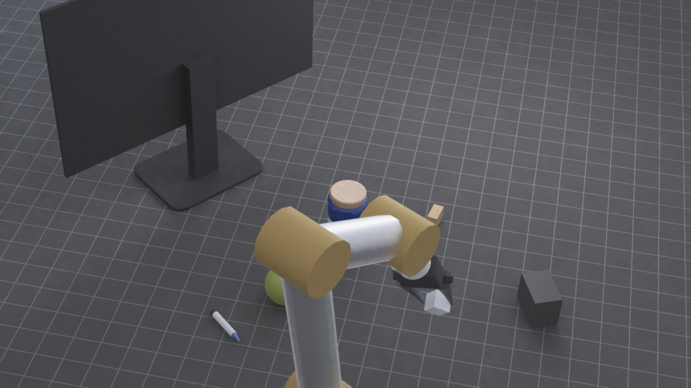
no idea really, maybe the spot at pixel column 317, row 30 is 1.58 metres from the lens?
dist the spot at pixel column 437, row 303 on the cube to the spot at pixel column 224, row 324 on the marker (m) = 0.38
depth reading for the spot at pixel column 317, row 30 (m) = 2.83
